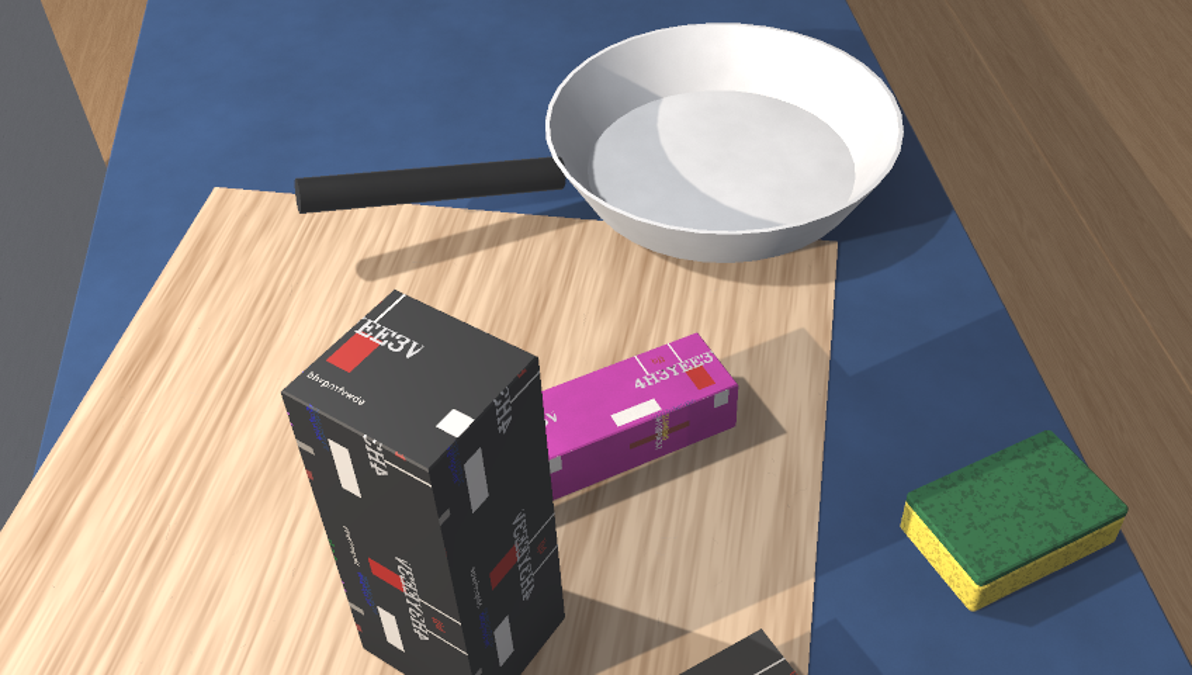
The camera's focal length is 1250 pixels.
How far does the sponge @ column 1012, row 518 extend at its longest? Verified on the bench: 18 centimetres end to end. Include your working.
True span = 18.0 cm (your figure)
No estimate is needed, so the answer is 18.0 cm.
